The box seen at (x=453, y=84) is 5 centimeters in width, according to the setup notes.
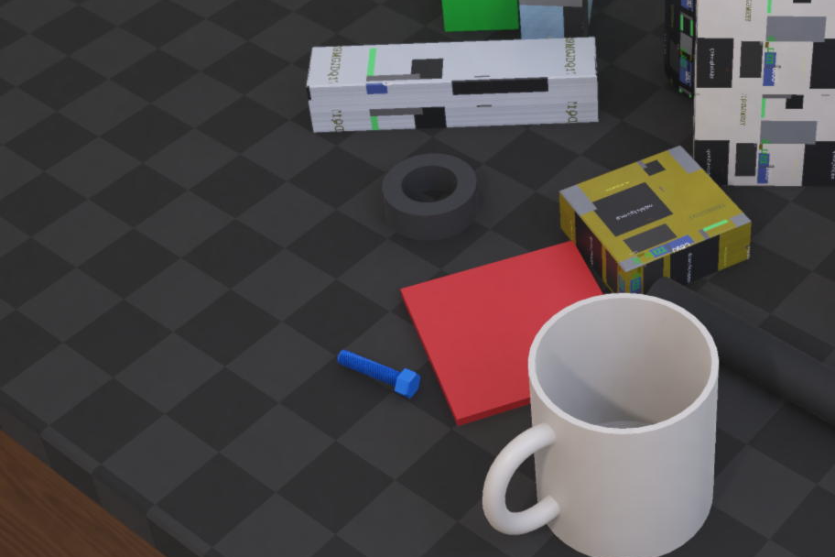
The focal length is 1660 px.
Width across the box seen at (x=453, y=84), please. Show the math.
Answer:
Physical size = 5.0 cm (your figure)
No estimate is needed, so the answer is 5.0 cm.
